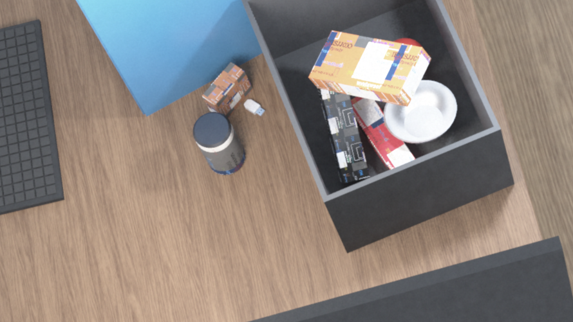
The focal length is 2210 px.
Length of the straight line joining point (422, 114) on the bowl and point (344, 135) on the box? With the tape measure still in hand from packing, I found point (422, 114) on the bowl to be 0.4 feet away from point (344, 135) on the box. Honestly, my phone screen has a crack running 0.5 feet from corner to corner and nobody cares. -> 0.4 feet
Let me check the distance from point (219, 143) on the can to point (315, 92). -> 0.6 feet
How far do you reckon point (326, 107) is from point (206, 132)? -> 0.6 feet
